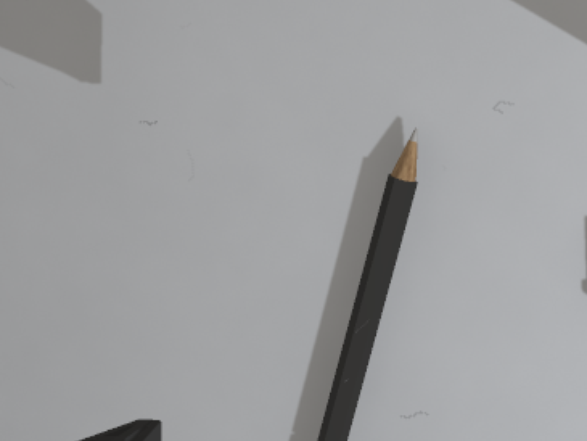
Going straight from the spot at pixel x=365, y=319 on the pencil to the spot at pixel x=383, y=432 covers 4.6 cm.
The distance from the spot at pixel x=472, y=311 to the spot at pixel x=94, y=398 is 13.9 cm.
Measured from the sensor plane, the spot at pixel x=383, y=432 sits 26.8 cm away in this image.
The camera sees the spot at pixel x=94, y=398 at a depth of 28.7 cm.
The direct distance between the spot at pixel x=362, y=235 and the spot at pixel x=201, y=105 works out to 7 cm.
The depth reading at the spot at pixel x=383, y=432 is 26.8 cm.
